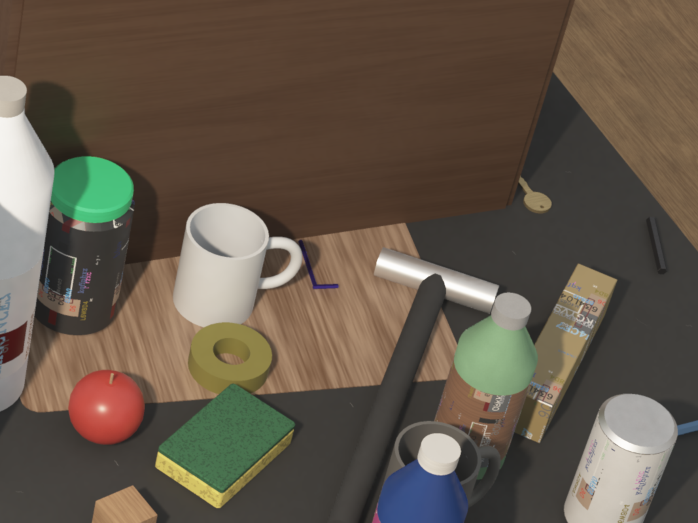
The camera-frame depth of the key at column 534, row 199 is 2.4 m.
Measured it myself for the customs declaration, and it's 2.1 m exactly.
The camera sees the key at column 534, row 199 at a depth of 2.1 m.
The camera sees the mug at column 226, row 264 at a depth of 1.9 m.
